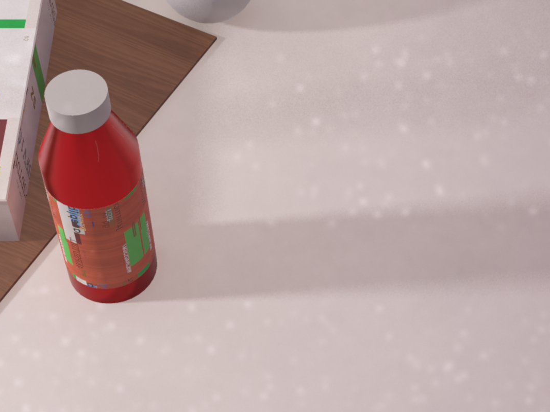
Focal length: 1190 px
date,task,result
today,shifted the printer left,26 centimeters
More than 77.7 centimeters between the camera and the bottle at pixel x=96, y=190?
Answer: No.
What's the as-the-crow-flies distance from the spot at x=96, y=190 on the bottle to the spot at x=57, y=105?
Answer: About 4.9 centimeters, straight-line.
